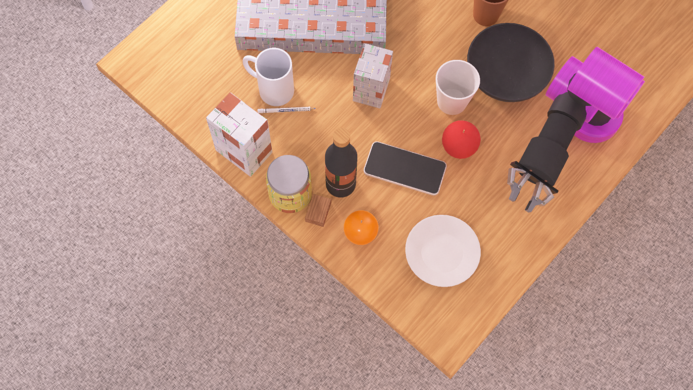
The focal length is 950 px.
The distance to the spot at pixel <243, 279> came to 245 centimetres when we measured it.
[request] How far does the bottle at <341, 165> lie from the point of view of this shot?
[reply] It's 172 centimetres away.
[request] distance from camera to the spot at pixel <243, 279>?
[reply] That's 245 centimetres.
